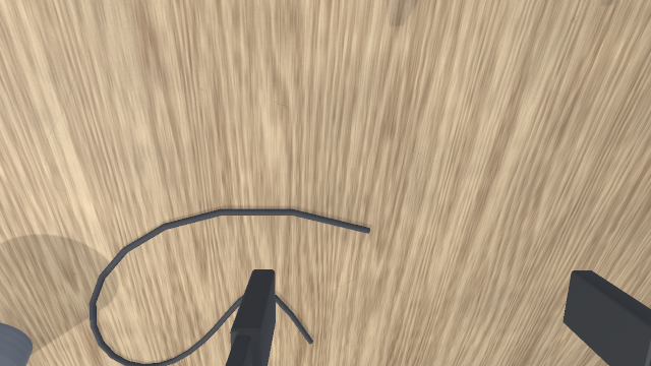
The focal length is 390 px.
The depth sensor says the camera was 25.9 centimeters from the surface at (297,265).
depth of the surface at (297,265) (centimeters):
25.9
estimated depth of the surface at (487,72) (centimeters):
20.6
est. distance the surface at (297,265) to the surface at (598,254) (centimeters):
23.8
